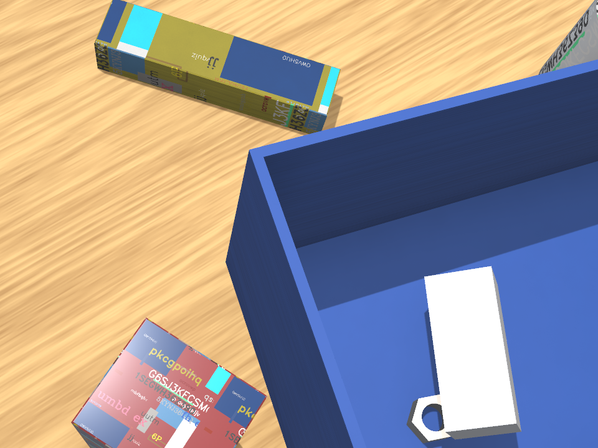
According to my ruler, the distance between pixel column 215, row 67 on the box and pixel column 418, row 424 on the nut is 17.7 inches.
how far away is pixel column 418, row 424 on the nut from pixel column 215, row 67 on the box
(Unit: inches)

17.7 inches.

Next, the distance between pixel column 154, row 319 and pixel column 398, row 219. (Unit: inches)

11.8 inches.

